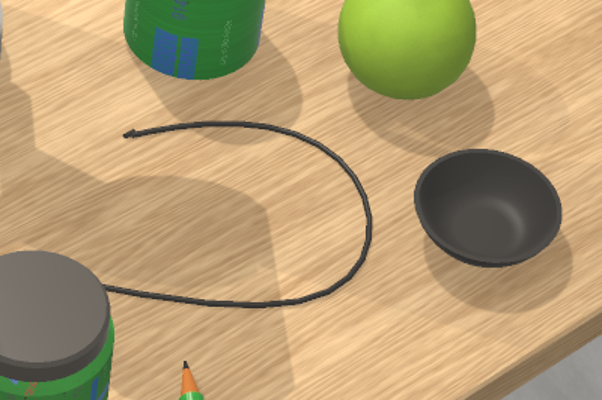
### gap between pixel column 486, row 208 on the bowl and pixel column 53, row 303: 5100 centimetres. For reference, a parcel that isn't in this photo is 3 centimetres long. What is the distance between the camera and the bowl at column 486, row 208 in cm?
~169 centimetres

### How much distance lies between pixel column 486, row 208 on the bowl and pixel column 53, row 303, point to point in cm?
I think there's been a mix-up: it looks like 35 centimetres, not 5100 centimetres.

